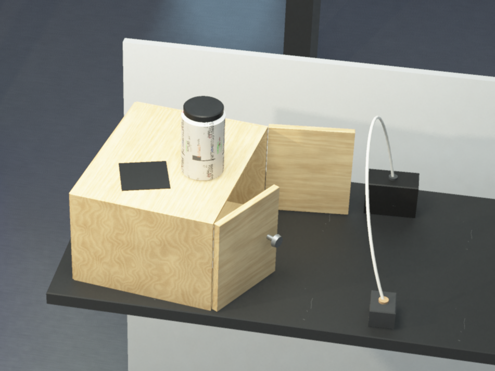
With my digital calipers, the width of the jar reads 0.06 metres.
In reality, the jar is 0.06 metres wide.
